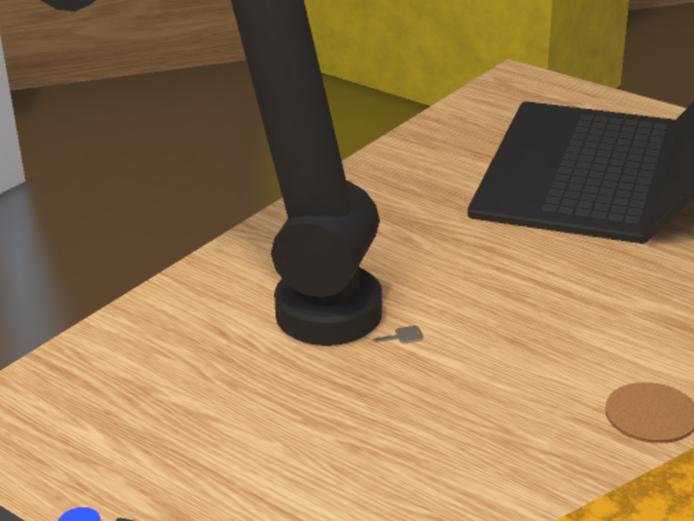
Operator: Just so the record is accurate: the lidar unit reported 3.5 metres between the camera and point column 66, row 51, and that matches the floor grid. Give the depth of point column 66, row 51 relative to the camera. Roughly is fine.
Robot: 3.5 metres
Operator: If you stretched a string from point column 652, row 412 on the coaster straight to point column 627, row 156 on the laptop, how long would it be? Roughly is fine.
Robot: About 0.5 metres
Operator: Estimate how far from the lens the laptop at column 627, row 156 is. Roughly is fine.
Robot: About 1.7 metres
